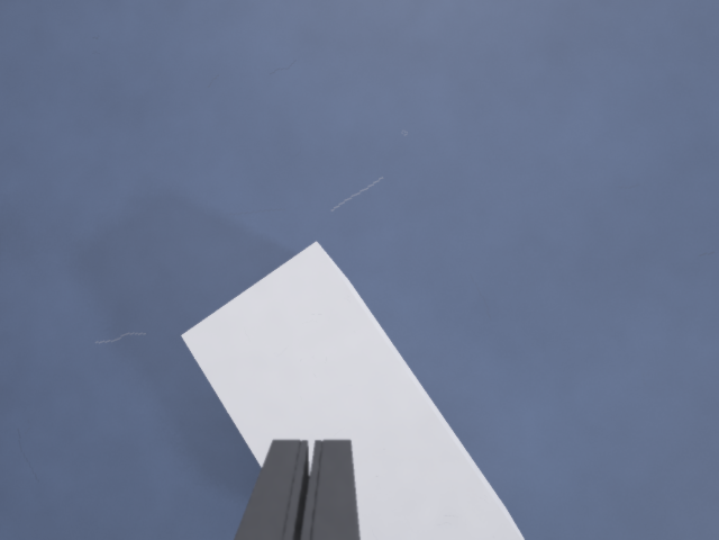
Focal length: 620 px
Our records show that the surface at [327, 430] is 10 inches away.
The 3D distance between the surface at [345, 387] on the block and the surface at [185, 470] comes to 6.4 inches.
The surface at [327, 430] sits 10 inches from the camera.
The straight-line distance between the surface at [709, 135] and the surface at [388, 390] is 10.2 inches.
